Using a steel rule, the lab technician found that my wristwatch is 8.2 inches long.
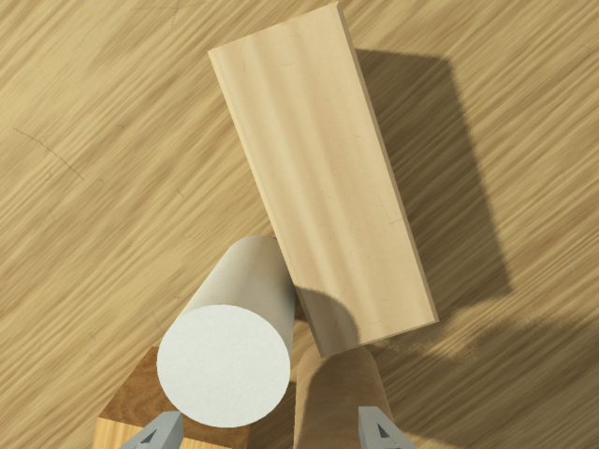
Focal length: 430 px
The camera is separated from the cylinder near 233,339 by 3.4 inches.
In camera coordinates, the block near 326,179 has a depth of 3.9 inches.
